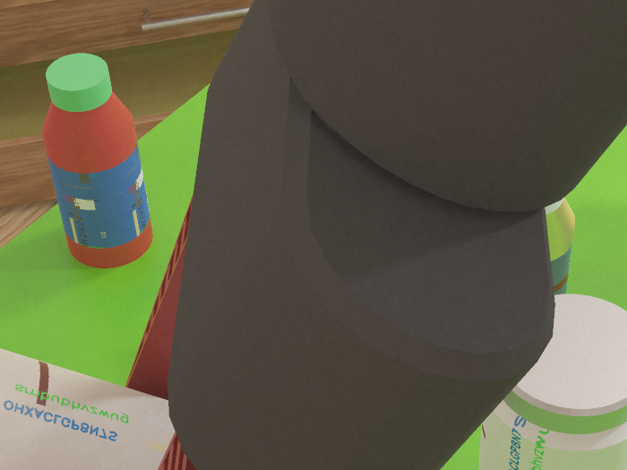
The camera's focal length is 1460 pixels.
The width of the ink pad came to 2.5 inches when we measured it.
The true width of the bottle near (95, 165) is 1.8 inches.
